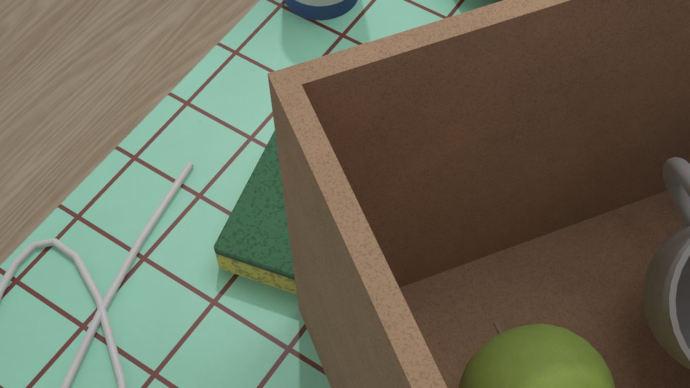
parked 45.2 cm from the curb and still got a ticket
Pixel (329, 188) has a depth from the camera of 36.2 cm.
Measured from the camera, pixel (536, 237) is 59.9 cm away.
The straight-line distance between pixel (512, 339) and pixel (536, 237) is 13.1 cm.
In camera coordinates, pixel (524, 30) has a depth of 42 cm.
